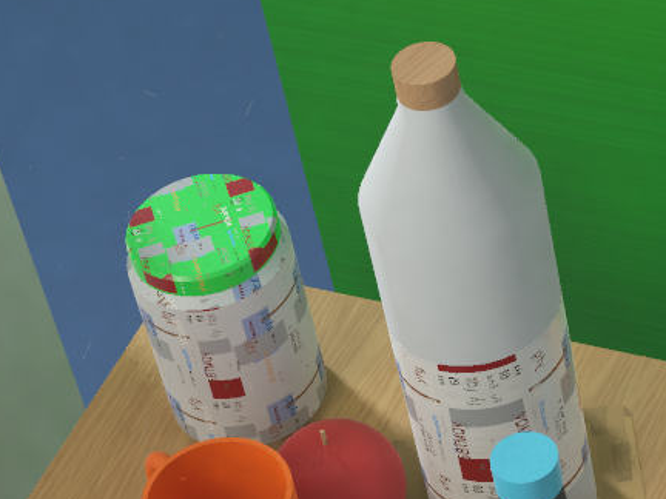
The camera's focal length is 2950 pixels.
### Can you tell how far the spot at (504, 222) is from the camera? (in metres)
1.38

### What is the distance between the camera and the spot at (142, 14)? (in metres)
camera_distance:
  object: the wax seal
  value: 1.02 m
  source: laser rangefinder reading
3.21

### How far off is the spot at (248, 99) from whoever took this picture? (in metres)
3.07

